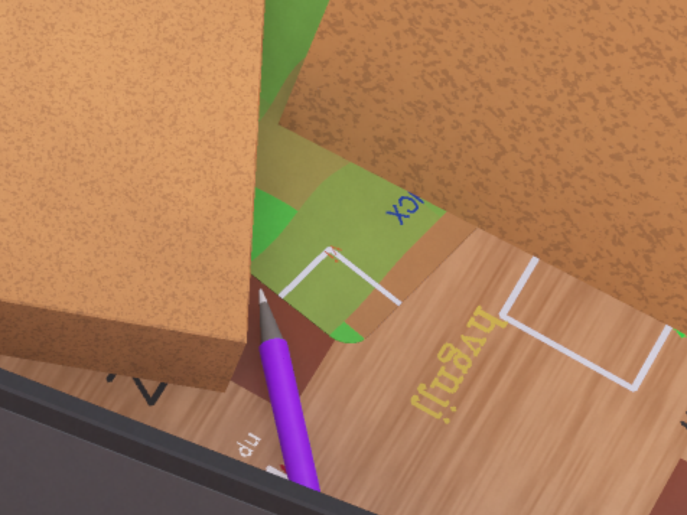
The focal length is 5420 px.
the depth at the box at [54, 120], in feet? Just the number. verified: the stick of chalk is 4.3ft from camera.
6.4
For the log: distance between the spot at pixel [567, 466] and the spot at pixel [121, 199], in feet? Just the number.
0.6
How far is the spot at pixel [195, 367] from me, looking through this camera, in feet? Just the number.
6.3
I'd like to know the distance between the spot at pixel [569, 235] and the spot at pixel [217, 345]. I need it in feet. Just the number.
0.5
